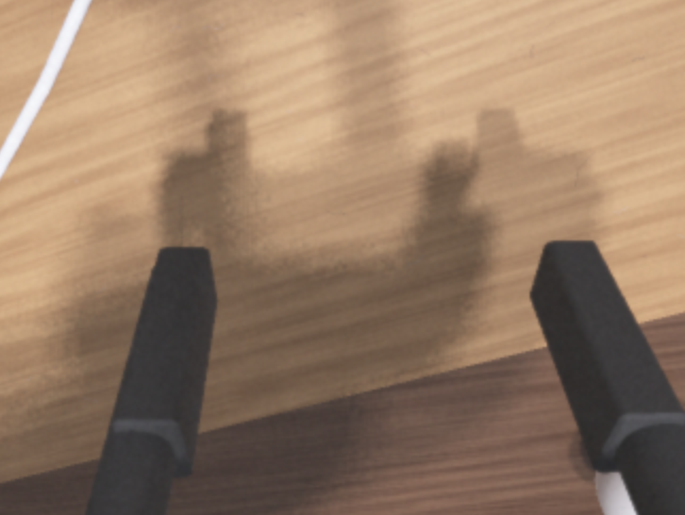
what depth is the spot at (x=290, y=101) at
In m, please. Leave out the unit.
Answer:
0.157
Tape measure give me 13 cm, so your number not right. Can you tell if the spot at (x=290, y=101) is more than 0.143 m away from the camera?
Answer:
no
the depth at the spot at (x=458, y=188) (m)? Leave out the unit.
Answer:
0.141
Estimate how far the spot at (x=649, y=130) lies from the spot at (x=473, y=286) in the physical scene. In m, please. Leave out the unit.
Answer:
0.052
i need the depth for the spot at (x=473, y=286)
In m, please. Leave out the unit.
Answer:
0.155
